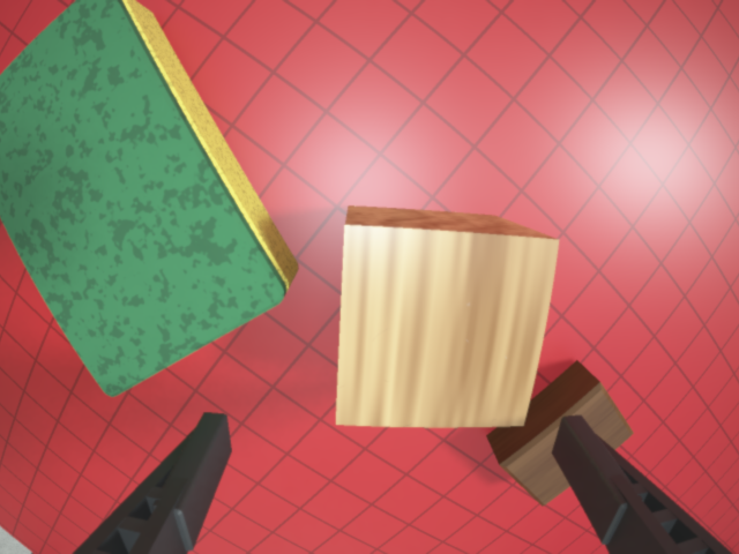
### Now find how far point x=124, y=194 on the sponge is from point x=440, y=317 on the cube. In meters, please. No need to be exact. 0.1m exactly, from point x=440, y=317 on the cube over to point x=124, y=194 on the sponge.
0.1m

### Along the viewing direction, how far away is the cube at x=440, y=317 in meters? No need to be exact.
about 0.11m

